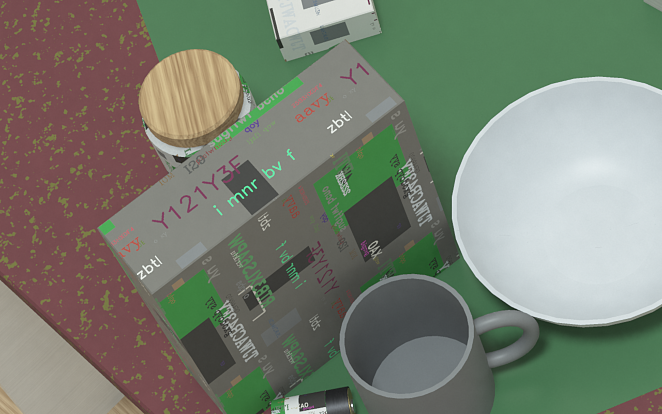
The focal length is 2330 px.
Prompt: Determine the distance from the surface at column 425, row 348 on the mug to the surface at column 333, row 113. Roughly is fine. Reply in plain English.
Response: Straight-line distance, the surface at column 425, row 348 on the mug to the surface at column 333, row 113: 0.2 meters.

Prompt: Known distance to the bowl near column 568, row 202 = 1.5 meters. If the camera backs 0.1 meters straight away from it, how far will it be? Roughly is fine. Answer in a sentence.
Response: It works out to 1.6 meters.

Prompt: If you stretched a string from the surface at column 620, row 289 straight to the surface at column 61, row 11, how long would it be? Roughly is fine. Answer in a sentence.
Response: The distance from the surface at column 620, row 289 to the surface at column 61, row 11 is 0.5 meters.

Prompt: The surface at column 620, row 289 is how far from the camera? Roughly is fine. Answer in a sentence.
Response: The surface at column 620, row 289 is at a depth of 1.5 meters.

